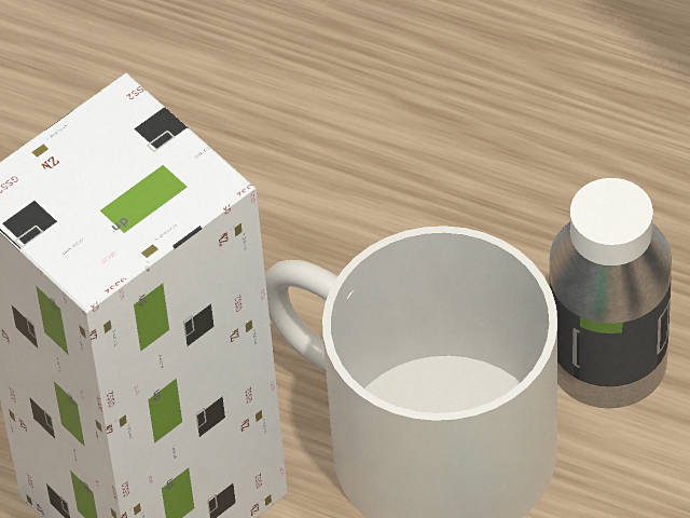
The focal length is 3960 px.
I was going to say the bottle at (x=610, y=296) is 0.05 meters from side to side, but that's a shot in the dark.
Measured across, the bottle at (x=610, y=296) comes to 0.04 meters.
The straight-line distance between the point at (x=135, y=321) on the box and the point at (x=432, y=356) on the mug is 0.21 meters.
